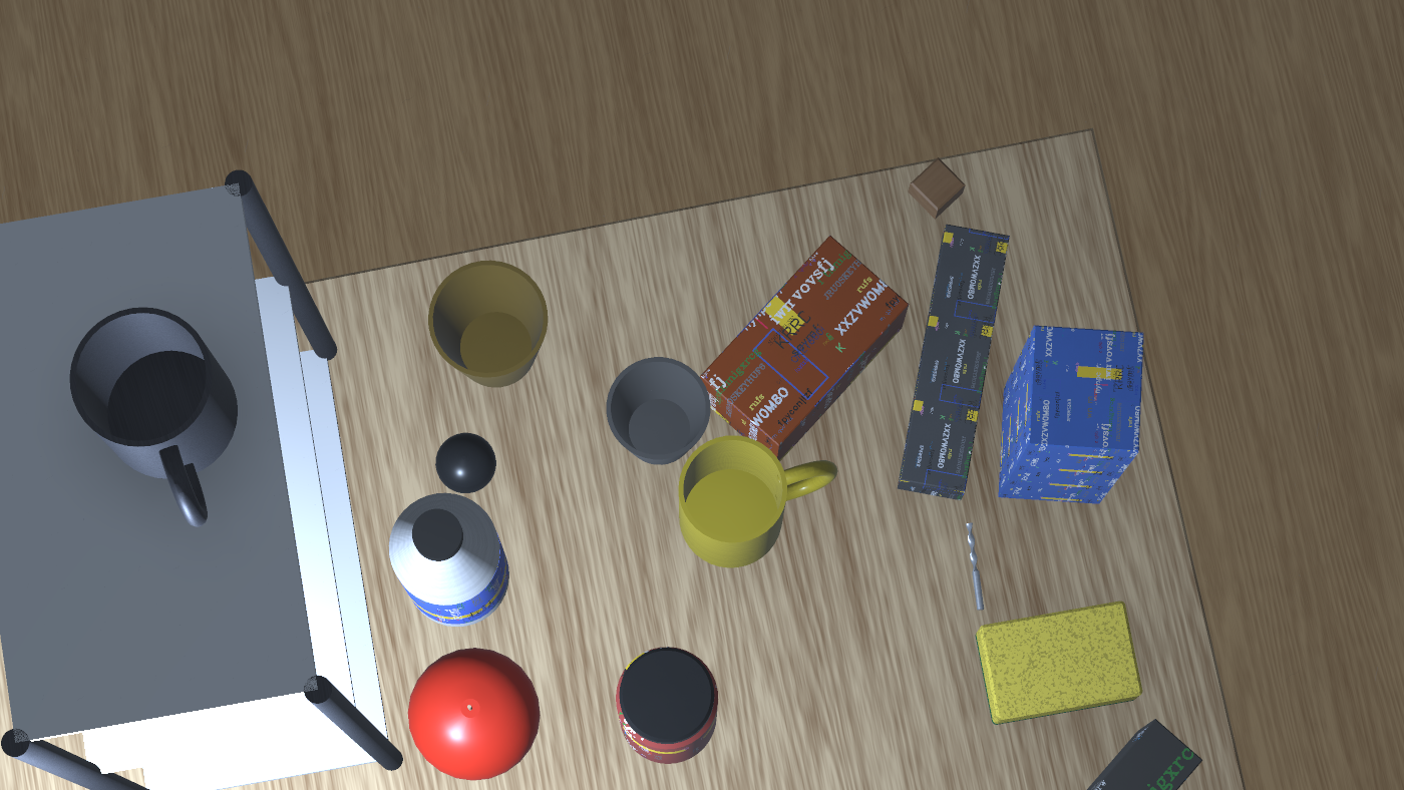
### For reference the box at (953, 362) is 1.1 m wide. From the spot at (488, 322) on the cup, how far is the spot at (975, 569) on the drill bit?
0.36 m.

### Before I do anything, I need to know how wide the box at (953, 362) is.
That 1.1 m doesn't fit this picture. I'd estimate 0.04 m.

